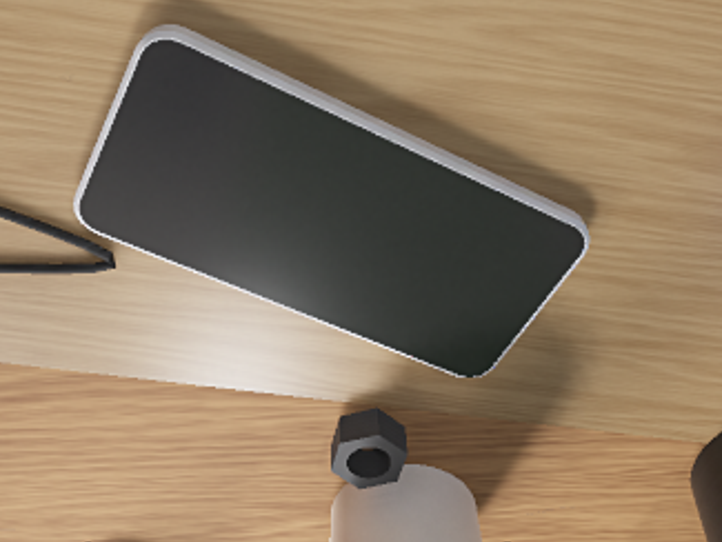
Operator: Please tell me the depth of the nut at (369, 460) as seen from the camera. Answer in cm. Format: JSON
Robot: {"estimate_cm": 31.8}
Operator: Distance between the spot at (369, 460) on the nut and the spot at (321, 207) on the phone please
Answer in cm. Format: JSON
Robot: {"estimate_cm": 11.8}
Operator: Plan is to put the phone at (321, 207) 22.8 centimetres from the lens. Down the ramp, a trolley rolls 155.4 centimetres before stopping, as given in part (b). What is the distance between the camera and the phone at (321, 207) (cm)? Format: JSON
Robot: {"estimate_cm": 24.5}
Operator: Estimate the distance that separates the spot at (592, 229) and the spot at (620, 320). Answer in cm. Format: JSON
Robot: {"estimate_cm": 4.1}
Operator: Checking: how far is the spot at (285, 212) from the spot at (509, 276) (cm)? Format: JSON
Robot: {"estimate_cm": 7.6}
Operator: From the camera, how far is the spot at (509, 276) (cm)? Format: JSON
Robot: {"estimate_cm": 26.2}
